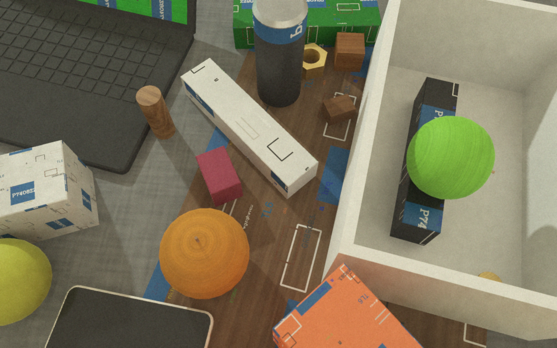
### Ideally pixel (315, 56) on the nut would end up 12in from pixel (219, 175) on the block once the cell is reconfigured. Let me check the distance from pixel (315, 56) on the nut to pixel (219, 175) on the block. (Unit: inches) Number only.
8.4

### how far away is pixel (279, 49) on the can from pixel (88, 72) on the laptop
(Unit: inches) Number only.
10.1

